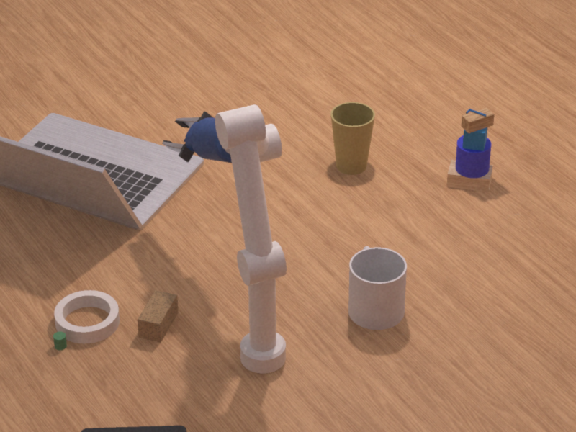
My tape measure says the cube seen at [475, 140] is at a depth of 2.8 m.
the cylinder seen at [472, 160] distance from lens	2.82 m
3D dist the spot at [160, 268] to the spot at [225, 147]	0.42 m
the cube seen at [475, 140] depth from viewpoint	2.8 m
